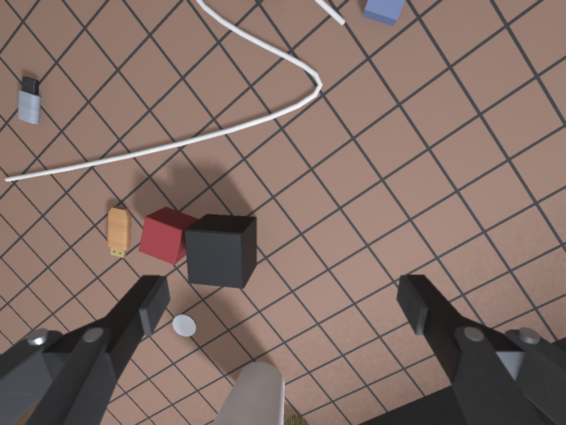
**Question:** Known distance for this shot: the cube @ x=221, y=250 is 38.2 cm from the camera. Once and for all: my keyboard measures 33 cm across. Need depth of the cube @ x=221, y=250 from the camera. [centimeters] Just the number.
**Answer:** 38.2

